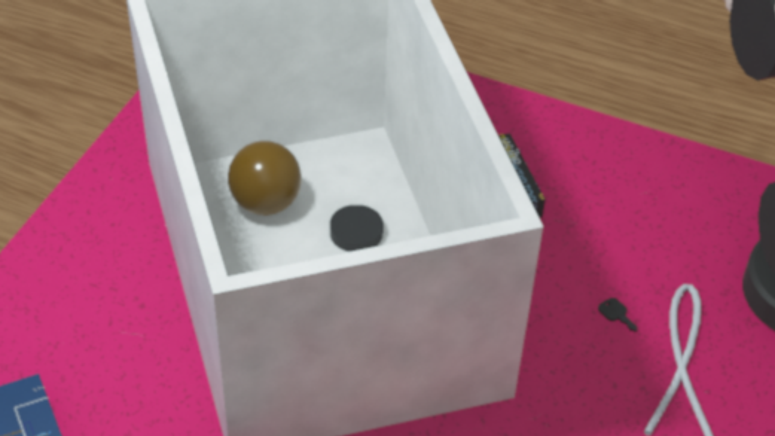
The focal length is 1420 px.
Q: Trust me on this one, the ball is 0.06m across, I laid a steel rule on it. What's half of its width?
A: 0.03m
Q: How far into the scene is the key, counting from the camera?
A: 1.13m
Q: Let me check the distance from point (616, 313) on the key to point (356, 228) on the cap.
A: 0.22m
